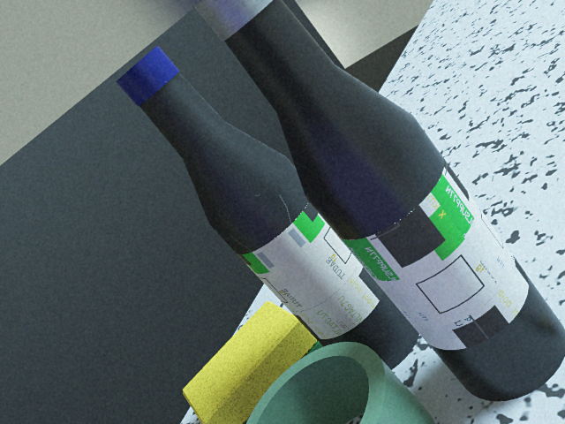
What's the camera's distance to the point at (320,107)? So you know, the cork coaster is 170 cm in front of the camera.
23.3 cm
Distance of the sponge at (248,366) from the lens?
40.9 cm
